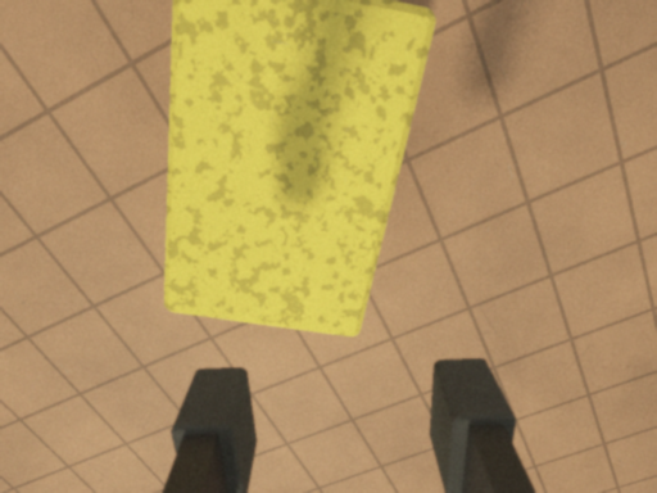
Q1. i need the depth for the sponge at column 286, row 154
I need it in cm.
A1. ~12 centimeters

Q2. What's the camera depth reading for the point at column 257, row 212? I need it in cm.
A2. ~12.6 centimeters

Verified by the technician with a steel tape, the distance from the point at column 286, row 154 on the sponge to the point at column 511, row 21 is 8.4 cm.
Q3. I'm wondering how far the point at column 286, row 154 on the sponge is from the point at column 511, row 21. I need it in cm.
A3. 8.4 centimeters

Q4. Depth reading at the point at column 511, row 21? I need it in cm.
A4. ~14.3 centimeters

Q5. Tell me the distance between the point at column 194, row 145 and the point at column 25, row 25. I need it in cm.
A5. ~7.2 centimeters

